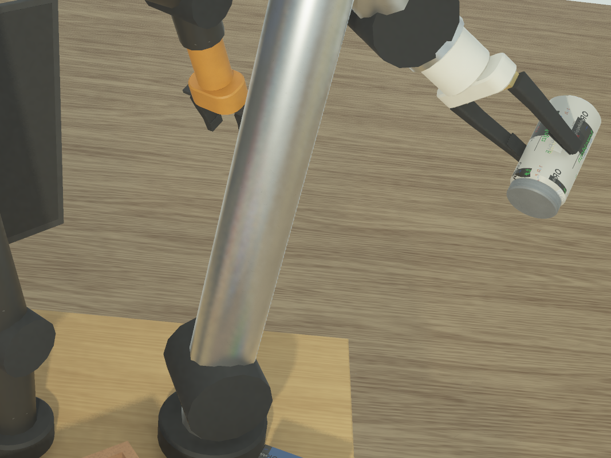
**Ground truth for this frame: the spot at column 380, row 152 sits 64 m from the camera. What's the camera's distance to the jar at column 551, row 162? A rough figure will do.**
about 1.12 m

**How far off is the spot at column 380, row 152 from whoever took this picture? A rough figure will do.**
It looks closer to 3.48 m, so I'd double-check that 64 m.

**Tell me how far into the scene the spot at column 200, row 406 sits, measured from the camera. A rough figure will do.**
about 1.1 m

